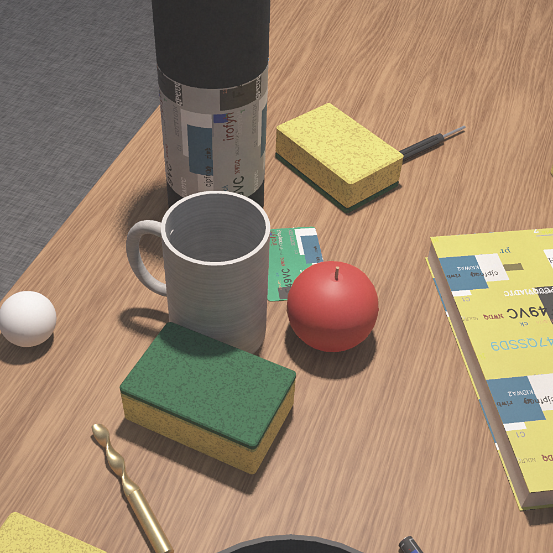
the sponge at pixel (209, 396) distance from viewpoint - 550 mm.
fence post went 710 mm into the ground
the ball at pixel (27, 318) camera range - 593 mm.
